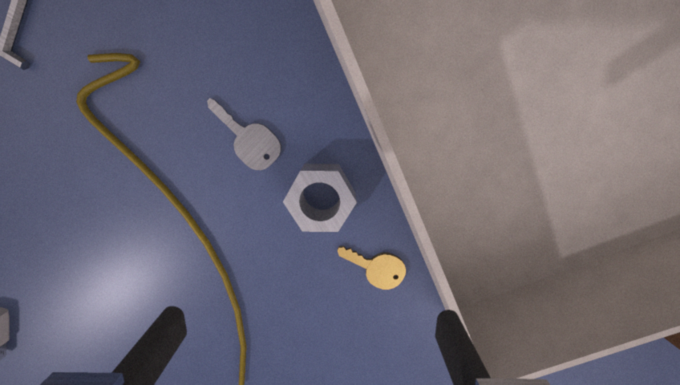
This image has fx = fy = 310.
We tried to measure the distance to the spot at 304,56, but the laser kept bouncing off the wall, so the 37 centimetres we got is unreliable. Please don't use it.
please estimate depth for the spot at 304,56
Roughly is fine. The camera is separated from the spot at 304,56 by 18 centimetres.
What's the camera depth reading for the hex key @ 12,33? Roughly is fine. The camera is separated from the hex key @ 12,33 by 18 centimetres.
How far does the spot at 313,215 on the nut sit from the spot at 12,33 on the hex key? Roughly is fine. The spot at 12,33 on the hex key and the spot at 313,215 on the nut are 20 centimetres apart.
